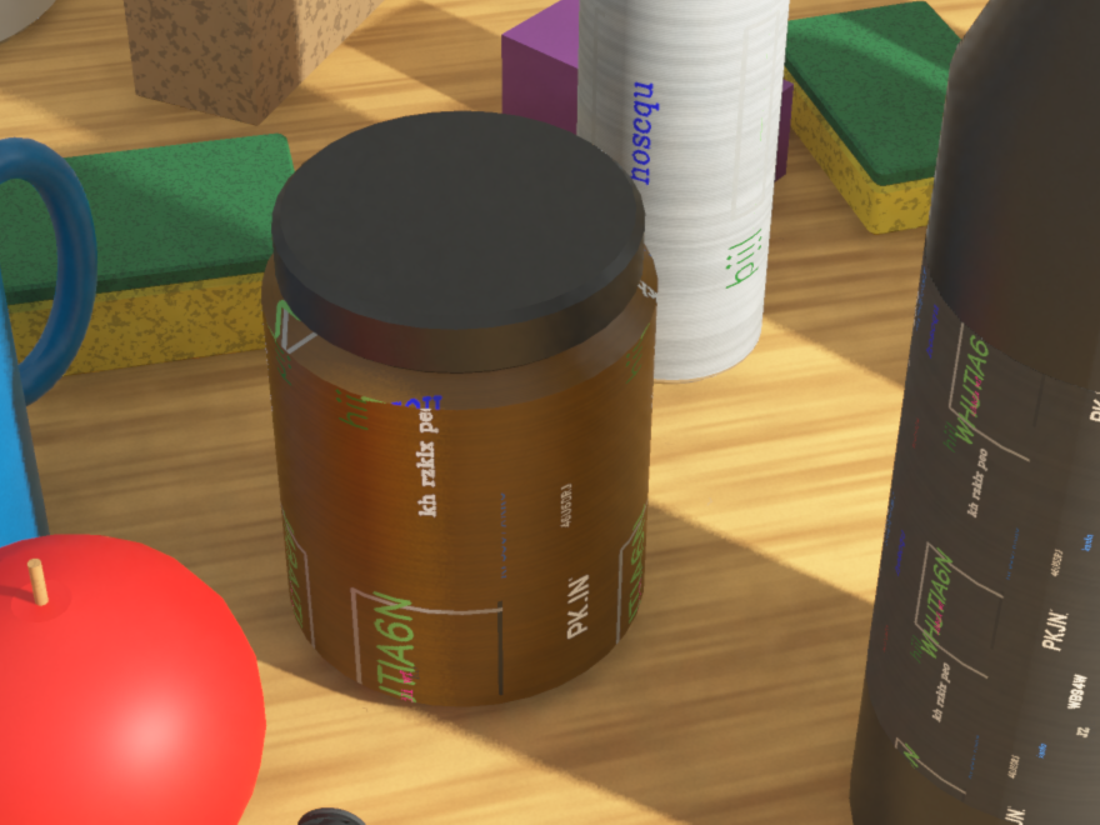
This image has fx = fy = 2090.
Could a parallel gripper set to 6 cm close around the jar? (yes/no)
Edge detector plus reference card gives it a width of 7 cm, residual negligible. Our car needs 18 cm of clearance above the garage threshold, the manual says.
no
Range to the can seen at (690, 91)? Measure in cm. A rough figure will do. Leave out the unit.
44
